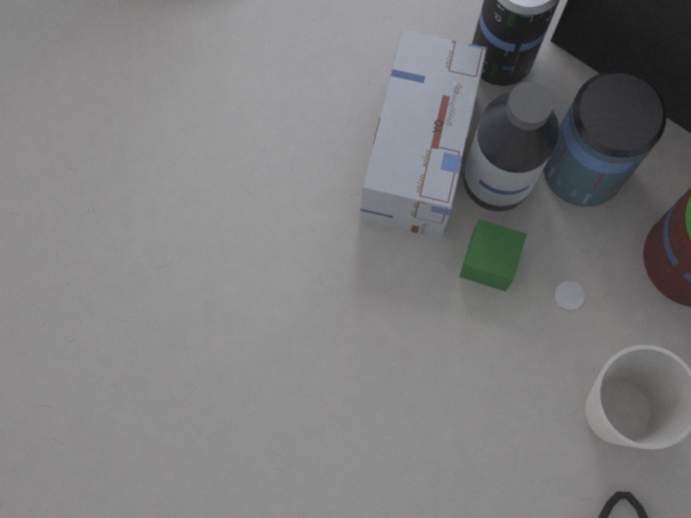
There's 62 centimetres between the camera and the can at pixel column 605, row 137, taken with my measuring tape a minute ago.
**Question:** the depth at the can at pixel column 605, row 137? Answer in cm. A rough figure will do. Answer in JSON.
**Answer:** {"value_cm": 62}

